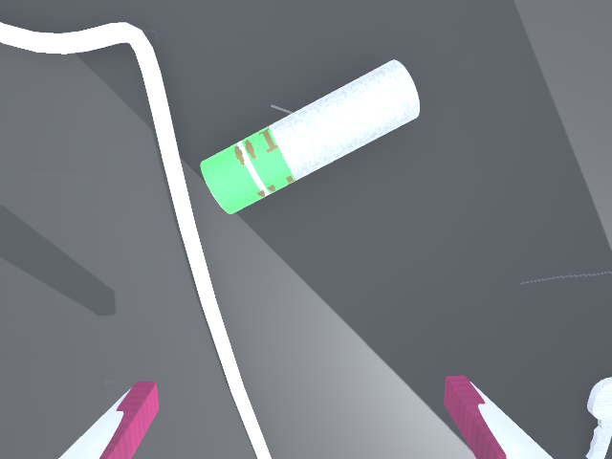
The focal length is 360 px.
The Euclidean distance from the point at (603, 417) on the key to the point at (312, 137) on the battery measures 18.7 cm.
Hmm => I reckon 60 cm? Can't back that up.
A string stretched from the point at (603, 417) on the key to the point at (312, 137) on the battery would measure 18.7 cm.
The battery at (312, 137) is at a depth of 10.1 cm.
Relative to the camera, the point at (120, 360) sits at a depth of 13.6 cm.
